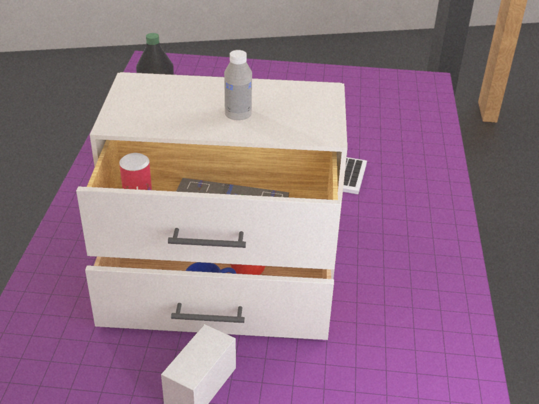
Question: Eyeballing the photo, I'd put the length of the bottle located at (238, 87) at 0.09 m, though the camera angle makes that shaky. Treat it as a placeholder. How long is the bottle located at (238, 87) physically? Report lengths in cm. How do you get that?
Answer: Distance from the camera ≈ 137.4 cm
Edge pixels: (238, 50), (238, 119)
Apparent span = 119 - 50 = 69 px
Focal length ≈ 740 px
Physical span = distance from the camera · apparent span / focal length = 137.4 · 69 / 740 = 12.8 cm
